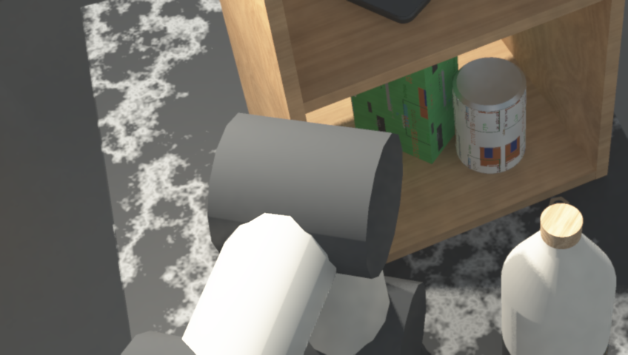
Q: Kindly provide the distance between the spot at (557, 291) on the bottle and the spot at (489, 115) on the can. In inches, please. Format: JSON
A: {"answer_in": 13.3}
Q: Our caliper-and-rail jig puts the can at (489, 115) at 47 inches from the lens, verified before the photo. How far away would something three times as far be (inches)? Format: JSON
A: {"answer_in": 141}
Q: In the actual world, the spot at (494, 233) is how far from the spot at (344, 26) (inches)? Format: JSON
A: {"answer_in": 12.1}
